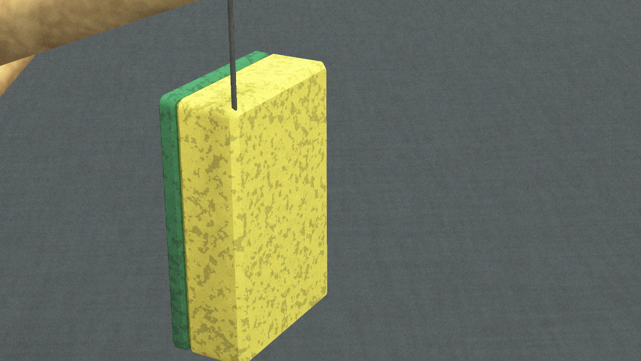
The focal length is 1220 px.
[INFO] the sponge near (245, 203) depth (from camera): 36.9 centimetres.
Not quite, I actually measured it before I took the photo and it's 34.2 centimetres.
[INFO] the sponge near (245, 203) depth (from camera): 34.2 centimetres.
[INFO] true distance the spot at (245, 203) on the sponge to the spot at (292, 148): 2.7 centimetres.
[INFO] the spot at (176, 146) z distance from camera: 34.3 centimetres.
